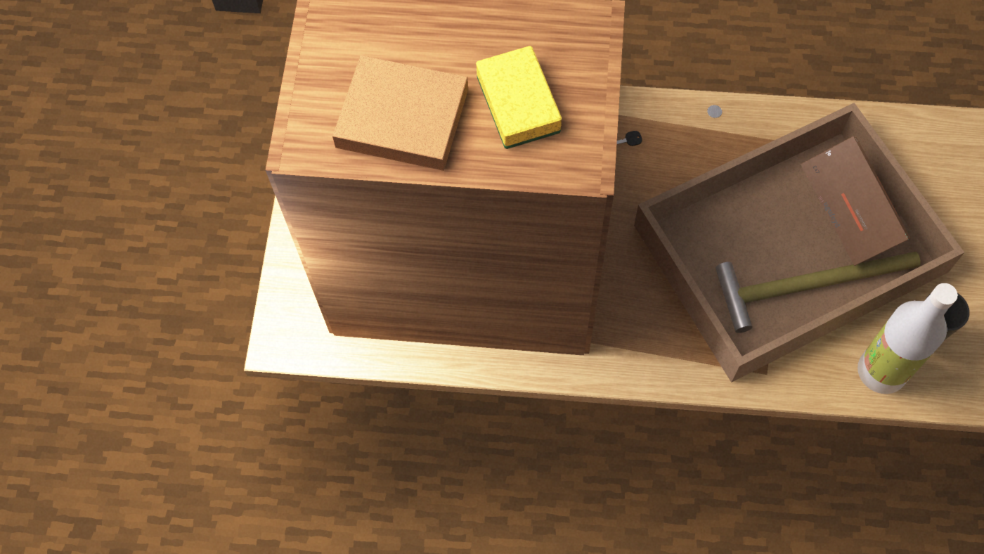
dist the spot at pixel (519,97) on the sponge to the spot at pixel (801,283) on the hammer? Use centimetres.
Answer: 69 centimeters.
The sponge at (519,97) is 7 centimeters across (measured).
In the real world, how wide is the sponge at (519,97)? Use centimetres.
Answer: 7 centimeters.
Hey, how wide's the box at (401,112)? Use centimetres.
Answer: 13 centimeters.
